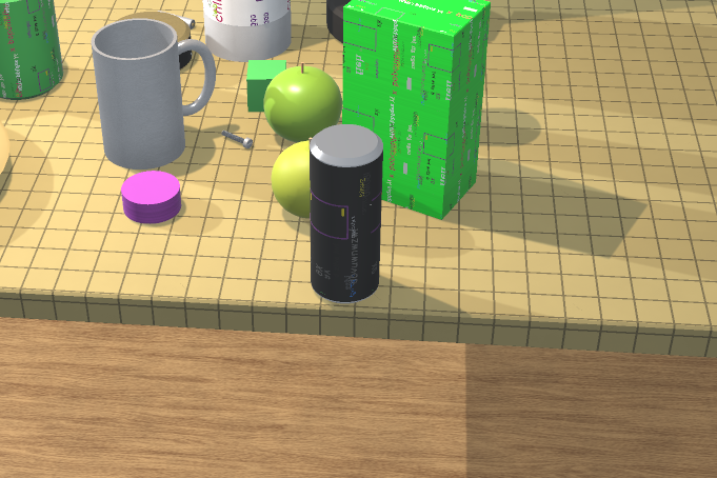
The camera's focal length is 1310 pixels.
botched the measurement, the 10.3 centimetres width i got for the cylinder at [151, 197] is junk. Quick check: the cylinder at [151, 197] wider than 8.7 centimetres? no
